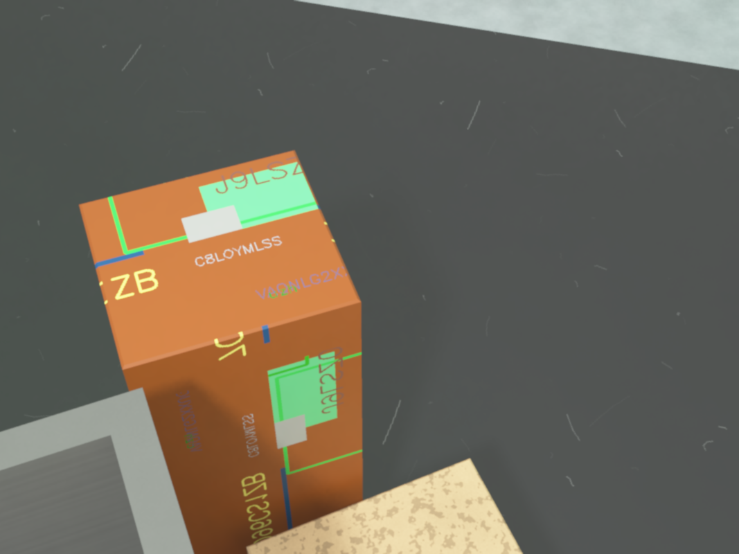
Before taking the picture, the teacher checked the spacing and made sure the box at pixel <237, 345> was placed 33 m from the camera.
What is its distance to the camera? Roughly 33 centimeters. The 33 m figure must have the wrong number or unit.
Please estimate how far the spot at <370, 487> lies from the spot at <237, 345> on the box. 20.7 centimeters
